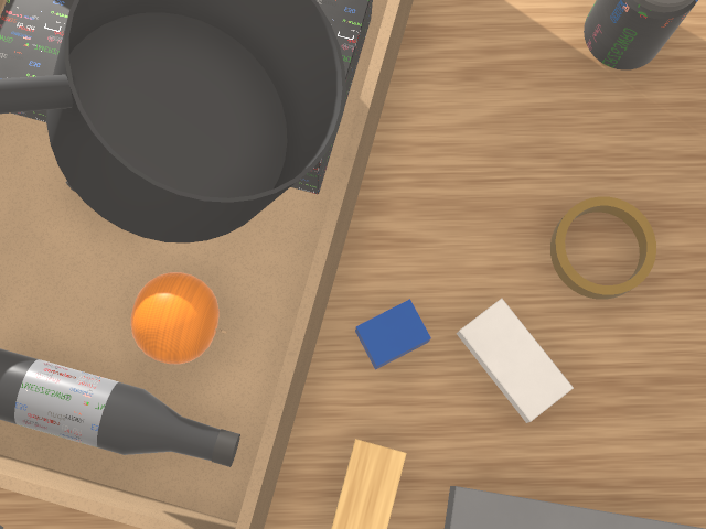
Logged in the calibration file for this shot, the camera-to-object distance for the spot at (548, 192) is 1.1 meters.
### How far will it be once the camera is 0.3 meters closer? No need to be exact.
0.8 meters

